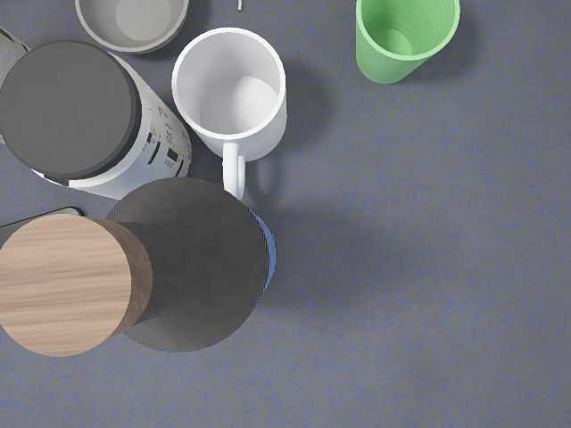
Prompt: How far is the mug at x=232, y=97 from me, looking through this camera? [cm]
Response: 41.3

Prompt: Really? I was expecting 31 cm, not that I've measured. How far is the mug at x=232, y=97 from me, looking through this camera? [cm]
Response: 41.3

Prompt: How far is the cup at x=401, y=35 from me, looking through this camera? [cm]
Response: 41.5

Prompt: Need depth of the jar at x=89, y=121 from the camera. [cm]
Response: 27.1

